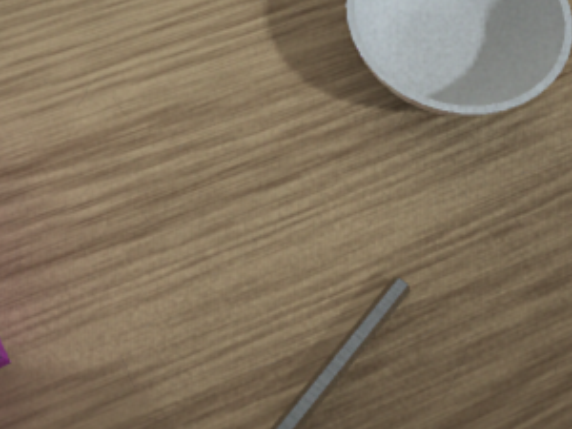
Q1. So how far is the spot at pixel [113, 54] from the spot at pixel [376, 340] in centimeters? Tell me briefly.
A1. 15 centimetres

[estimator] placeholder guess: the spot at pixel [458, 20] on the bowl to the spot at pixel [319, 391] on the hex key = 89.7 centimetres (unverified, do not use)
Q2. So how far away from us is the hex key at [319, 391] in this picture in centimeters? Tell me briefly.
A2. Approximately 23 centimetres.

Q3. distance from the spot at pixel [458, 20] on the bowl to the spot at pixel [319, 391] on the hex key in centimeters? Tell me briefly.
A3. approx 16.3 centimetres

